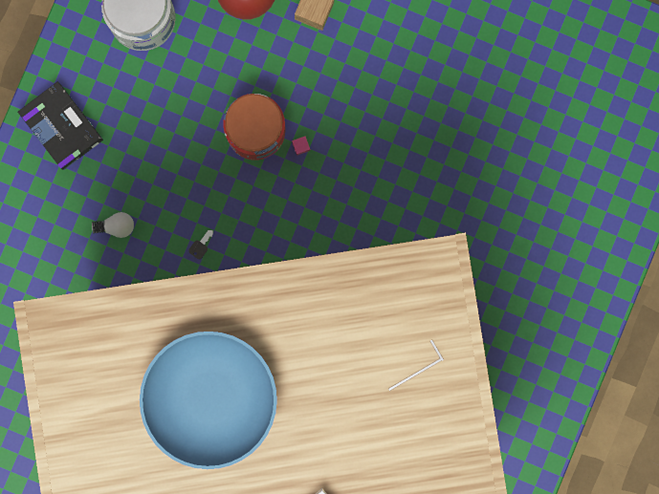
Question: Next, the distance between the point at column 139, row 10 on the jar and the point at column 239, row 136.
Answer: Roughly 0.2 meters

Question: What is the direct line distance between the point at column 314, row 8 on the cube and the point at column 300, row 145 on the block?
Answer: Roughly 0.18 meters

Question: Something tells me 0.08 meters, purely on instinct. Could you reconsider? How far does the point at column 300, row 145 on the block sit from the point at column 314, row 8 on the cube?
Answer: Roughly 0.18 meters

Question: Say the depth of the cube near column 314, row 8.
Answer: Roughly 2.07 meters

